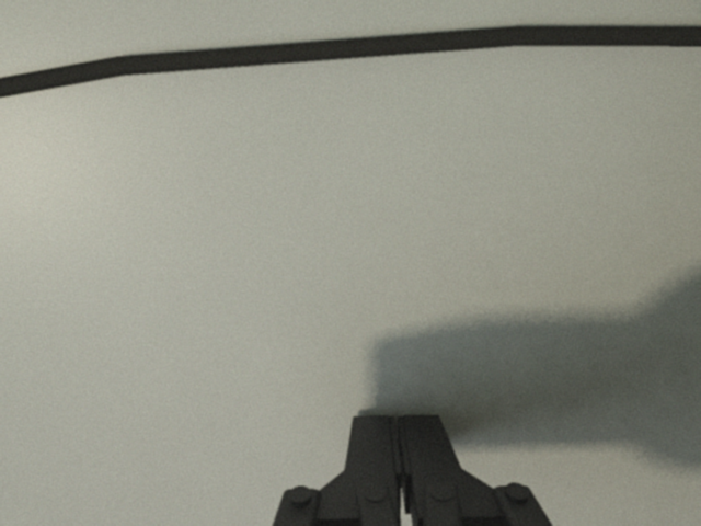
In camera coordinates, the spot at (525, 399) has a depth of 5.4 inches.
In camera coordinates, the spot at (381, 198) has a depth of 4.6 inches.
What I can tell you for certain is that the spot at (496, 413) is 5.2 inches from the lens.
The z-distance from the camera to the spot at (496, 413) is 5.2 inches.
